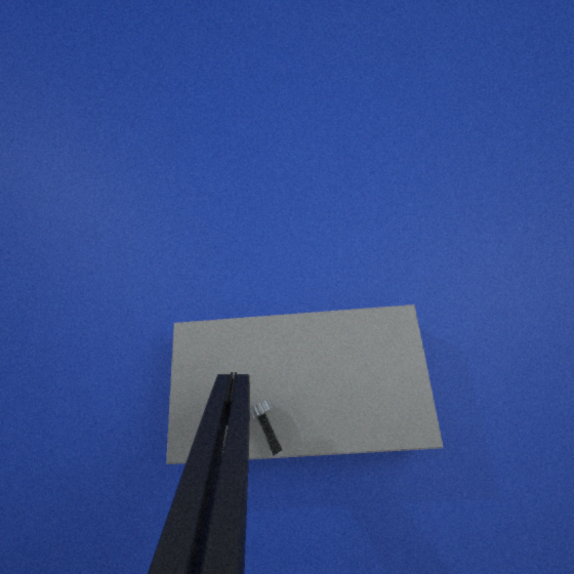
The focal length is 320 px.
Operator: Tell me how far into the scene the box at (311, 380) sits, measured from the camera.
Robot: 17.2 cm.
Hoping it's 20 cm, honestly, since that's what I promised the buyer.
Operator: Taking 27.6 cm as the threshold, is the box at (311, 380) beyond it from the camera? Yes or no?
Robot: No.
